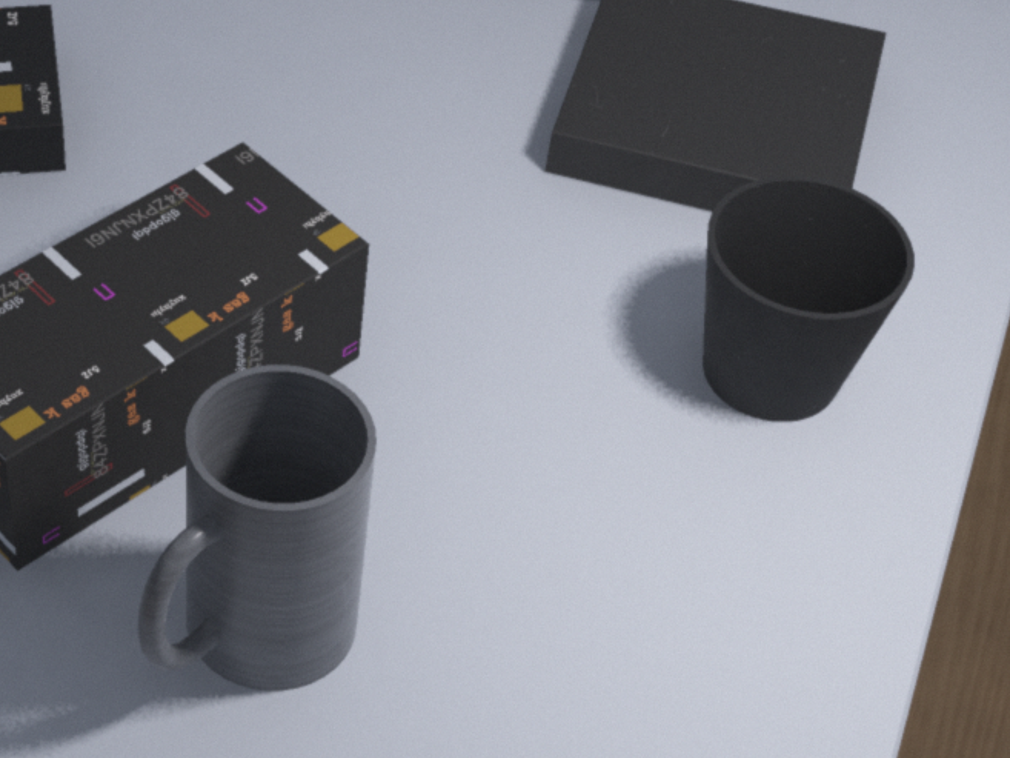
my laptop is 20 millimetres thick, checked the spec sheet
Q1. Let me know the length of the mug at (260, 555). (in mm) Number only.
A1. 127

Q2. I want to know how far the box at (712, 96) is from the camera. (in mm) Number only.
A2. 978

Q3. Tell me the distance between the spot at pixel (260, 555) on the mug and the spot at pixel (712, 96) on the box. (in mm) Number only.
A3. 394

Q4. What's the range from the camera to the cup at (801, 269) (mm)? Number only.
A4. 890

